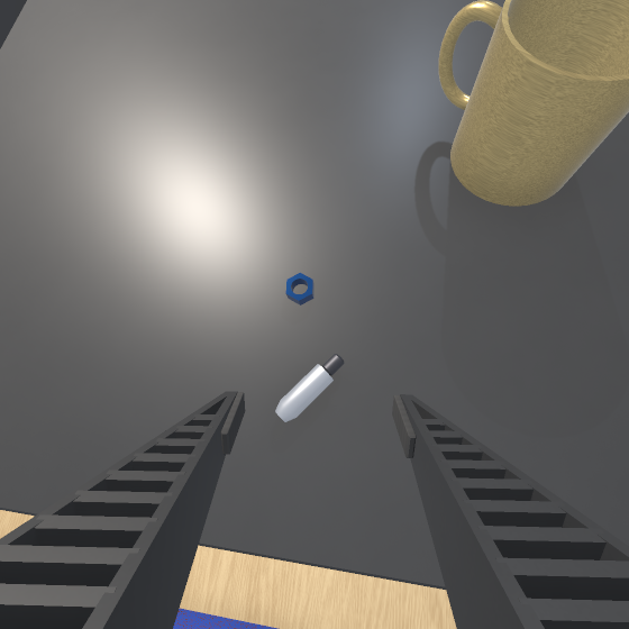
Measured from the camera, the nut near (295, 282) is 25.7cm away.
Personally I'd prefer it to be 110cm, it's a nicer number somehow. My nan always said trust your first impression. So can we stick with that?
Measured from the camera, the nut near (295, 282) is 25.7cm away.
